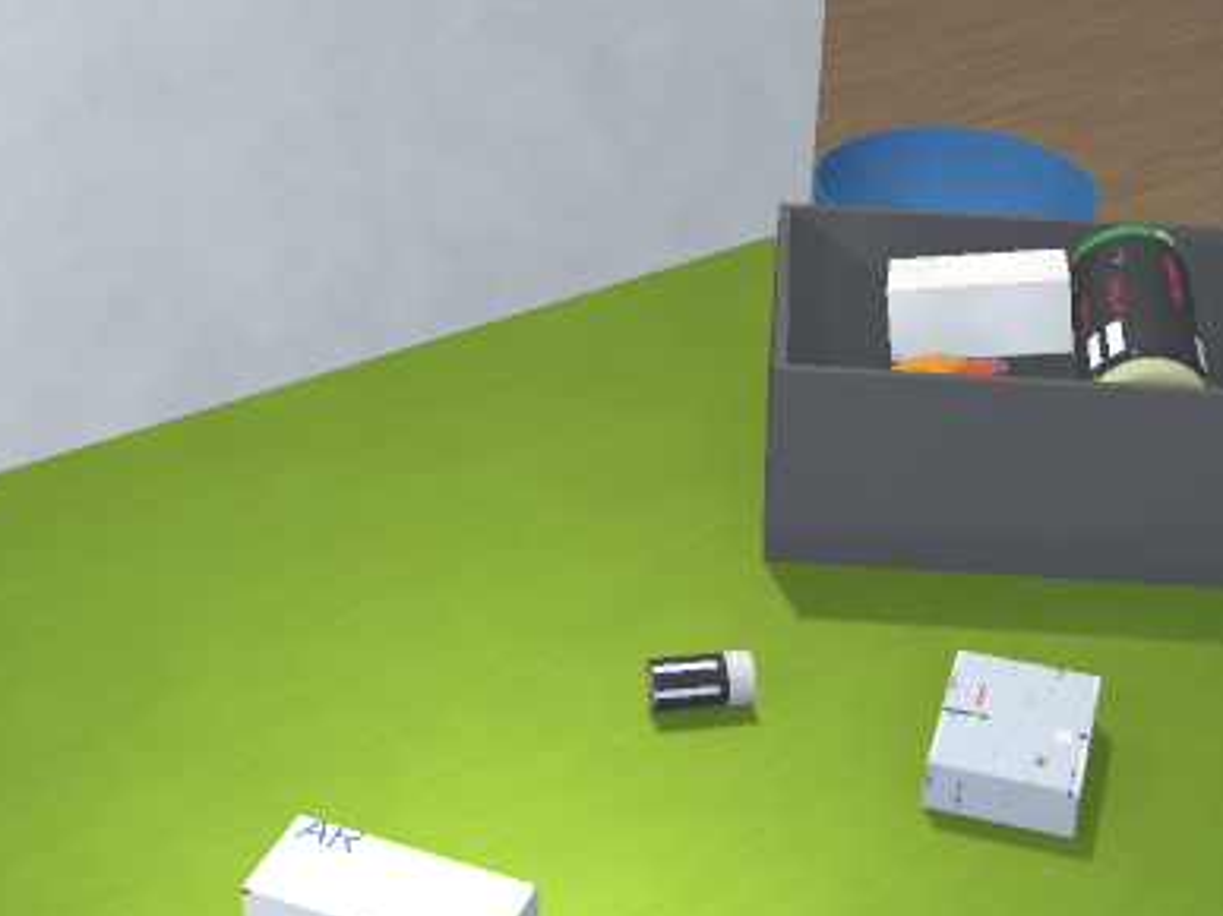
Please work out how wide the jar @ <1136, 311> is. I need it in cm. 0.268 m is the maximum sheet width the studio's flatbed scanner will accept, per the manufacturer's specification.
That'd be about 6.6 cm.
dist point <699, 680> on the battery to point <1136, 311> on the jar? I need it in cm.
The distance is about 32.5 cm.
